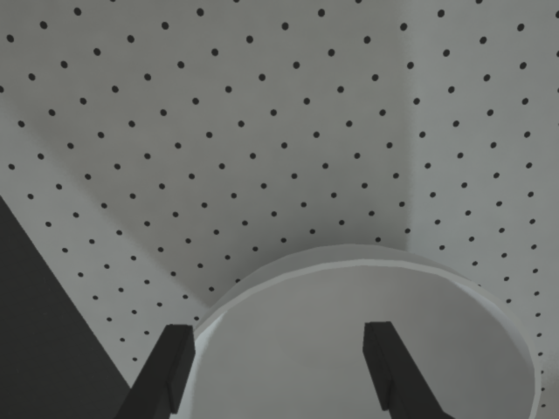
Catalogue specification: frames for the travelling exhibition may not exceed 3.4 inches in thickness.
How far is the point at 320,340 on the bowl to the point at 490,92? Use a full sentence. In the real scene, the point at 320,340 on the bowl and the point at 490,92 are separated by 7.4 inches, point to point.
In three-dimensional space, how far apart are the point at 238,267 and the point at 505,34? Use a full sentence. Measured in 3D, the distance from the point at 238,267 to the point at 505,34 is 7.8 inches.
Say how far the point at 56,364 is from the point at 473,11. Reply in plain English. Straight-line distance, the point at 56,364 to the point at 473,11: 53.2 inches.
